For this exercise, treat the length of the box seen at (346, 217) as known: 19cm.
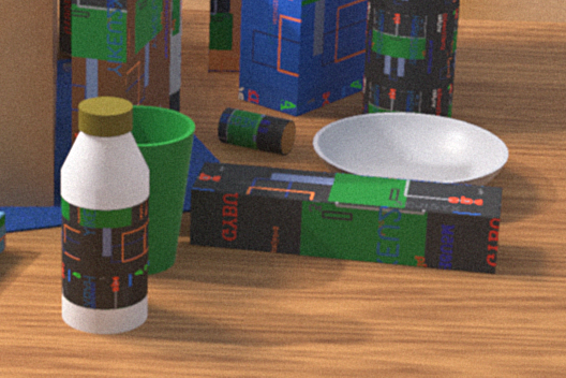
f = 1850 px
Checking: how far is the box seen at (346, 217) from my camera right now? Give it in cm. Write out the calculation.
Physical size ≈ 19.0 cm, as given
Endpoints: (191, 203), (498, 231)
Apparent size = √((498 - 191)² + (231 - 203)²) = 308 px
Distance from the camera = focal length · physical size / apparent size = 1850 · 19.0 / 308 = 114.1 cm
